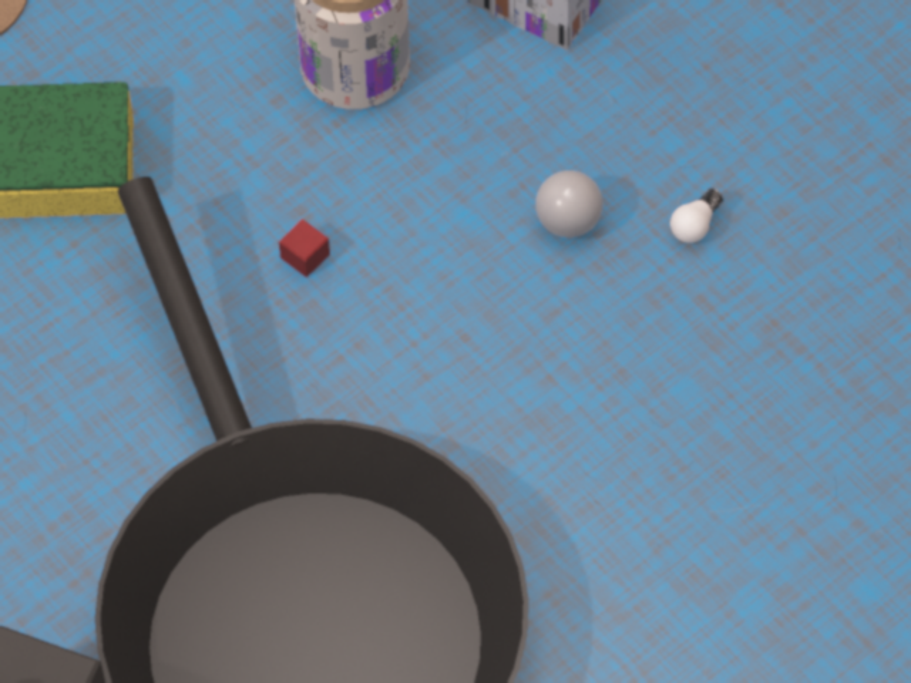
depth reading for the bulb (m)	2.2
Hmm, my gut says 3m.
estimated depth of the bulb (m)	2.2
